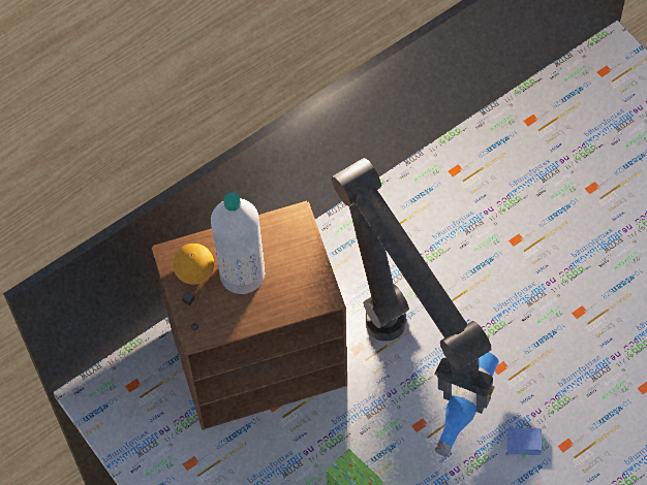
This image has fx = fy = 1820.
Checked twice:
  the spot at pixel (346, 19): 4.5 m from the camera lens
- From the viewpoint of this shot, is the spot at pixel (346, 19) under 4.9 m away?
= yes
